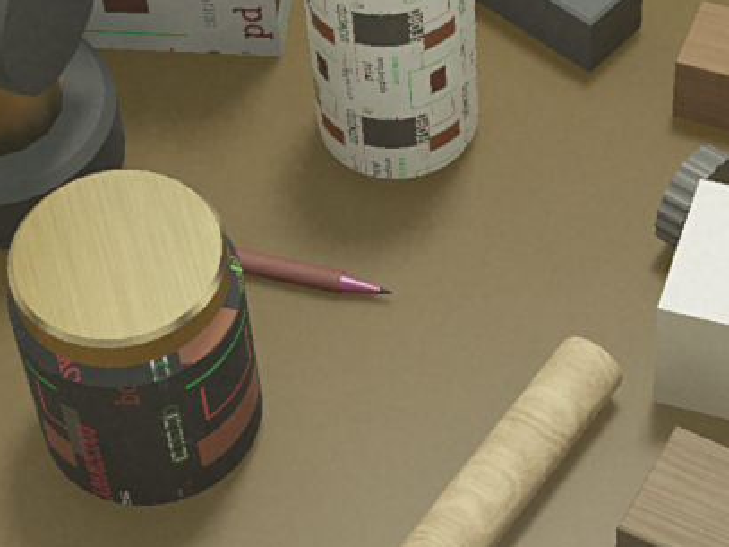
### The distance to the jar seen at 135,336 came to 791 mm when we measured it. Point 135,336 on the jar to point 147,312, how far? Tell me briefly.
Measured point to point, point 135,336 on the jar and point 147,312 are 9 mm apart.

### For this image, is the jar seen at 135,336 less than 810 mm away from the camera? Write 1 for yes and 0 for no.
1

